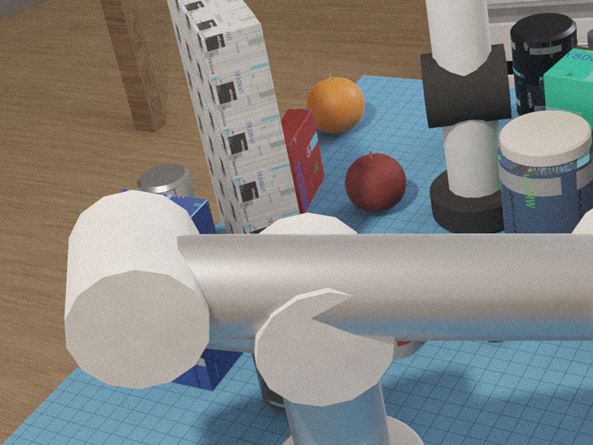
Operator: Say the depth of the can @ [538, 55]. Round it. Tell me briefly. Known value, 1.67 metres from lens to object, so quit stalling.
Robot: It's 1.67 metres, as stated.
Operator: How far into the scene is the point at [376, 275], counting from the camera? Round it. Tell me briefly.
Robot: That's 0.99 metres.
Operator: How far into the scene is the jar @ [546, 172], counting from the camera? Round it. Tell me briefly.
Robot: 1.32 metres.
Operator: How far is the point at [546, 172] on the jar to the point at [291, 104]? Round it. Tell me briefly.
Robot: It comes to 2.89 metres.
